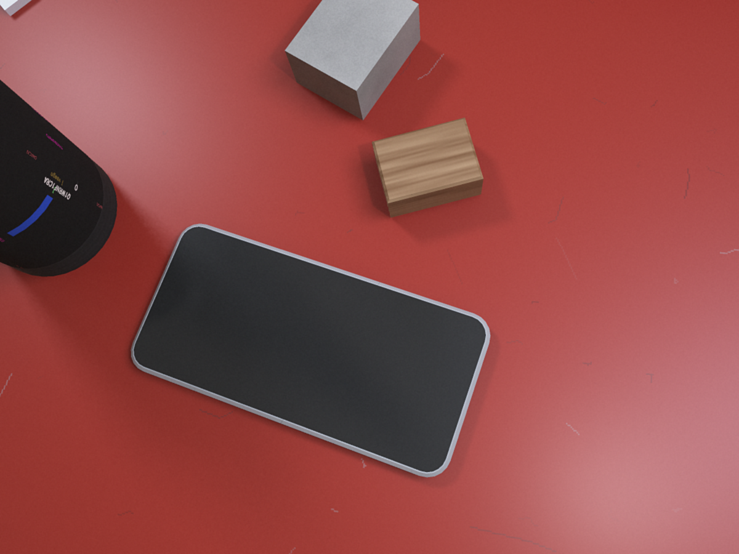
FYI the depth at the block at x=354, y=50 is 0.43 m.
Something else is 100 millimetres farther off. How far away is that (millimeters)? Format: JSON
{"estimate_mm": 530}
